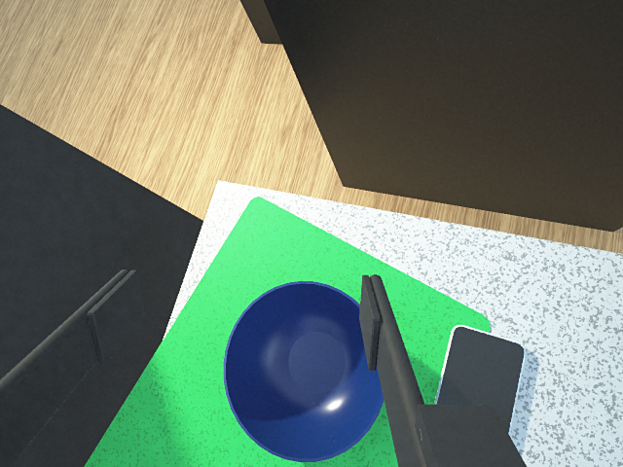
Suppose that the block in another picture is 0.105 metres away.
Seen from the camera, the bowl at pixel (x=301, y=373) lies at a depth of 0.446 metres.
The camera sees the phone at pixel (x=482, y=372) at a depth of 0.395 metres.
